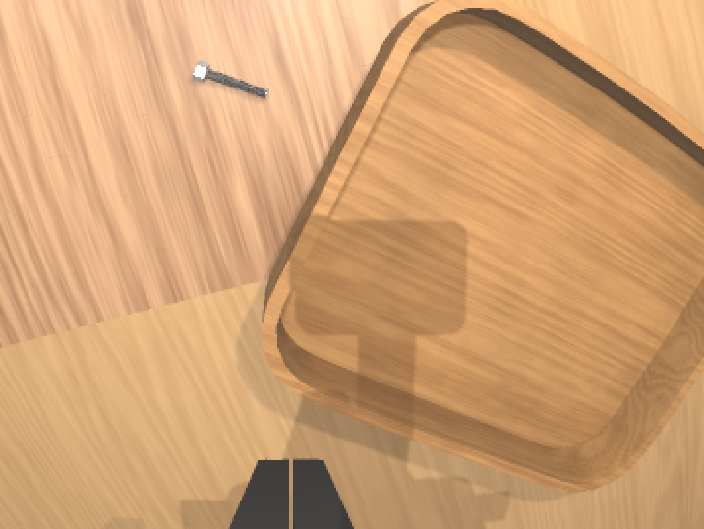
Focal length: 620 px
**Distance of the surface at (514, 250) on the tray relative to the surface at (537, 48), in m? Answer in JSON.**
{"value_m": 0.12}

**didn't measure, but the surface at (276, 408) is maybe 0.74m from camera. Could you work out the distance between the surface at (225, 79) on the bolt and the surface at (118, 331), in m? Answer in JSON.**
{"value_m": 0.16}

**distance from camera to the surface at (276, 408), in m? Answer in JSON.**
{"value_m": 0.38}

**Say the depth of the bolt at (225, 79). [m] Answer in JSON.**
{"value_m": 0.3}

